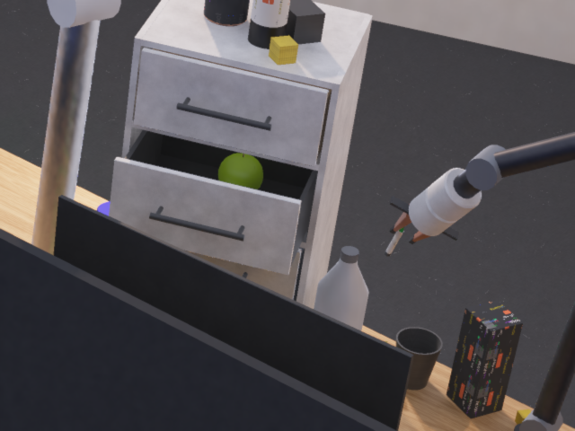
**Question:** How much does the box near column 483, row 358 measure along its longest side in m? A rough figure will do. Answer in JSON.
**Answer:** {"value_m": 0.2}

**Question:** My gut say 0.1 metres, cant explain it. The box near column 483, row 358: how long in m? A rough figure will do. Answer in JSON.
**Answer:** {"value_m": 0.2}

